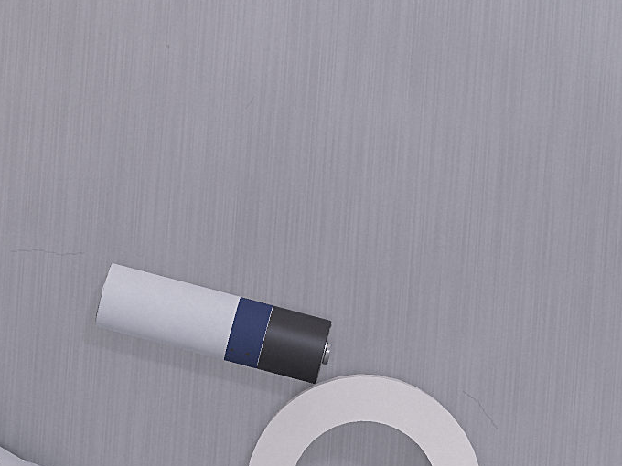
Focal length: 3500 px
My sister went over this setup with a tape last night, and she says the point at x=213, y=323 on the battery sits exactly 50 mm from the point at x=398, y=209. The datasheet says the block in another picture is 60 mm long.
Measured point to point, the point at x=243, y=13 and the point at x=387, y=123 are 40 mm apart.
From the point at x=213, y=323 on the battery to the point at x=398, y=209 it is 50 mm.
